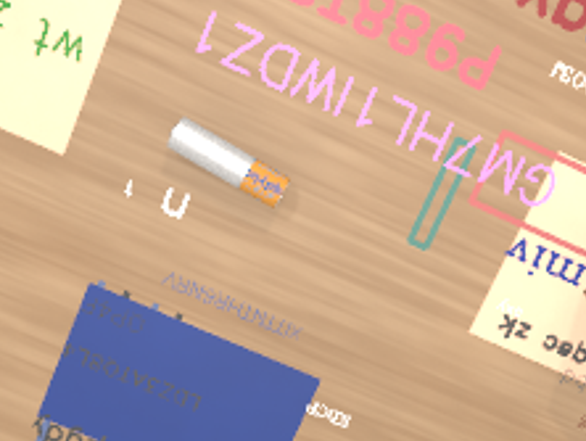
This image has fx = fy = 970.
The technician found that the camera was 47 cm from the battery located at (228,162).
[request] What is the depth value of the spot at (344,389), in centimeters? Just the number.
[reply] 50
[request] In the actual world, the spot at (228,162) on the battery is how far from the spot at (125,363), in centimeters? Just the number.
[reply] 12
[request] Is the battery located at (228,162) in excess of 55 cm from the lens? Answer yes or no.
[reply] no
